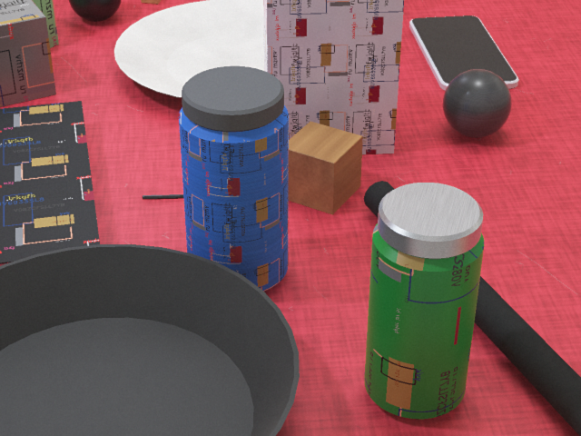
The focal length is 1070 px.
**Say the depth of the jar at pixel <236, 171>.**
67.4 cm

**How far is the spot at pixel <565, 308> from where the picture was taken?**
73 cm

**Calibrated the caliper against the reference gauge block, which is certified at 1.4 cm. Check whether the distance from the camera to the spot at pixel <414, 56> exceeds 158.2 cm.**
no

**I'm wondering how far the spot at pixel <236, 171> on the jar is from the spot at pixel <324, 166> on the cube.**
14.2 cm

